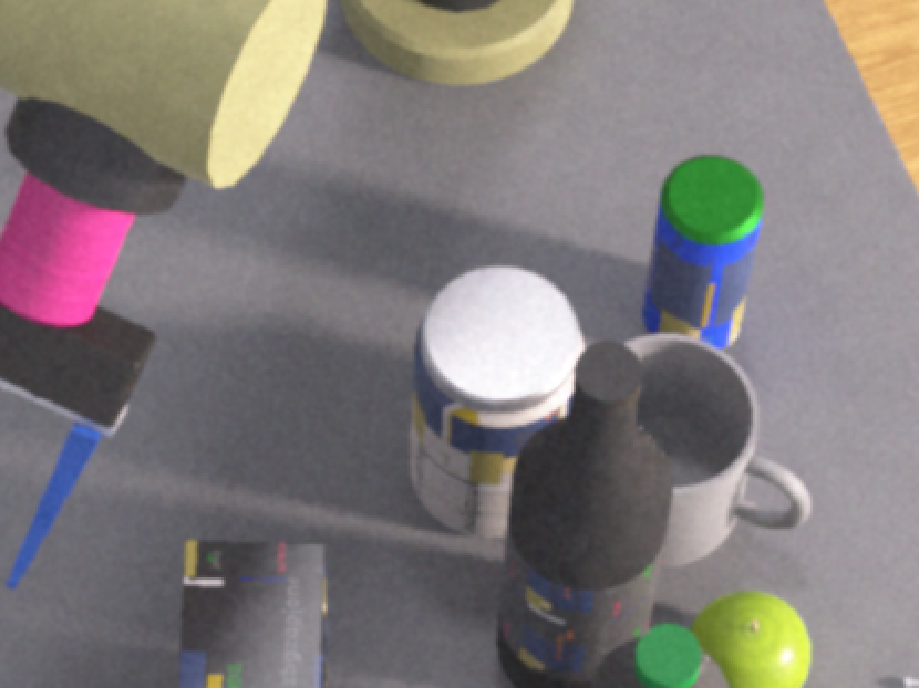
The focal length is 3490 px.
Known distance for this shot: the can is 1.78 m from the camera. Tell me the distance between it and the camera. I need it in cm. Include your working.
Depth ≈ 178.0 cm (given)
There's nothing to calculate: the depth is 178.0 cm.
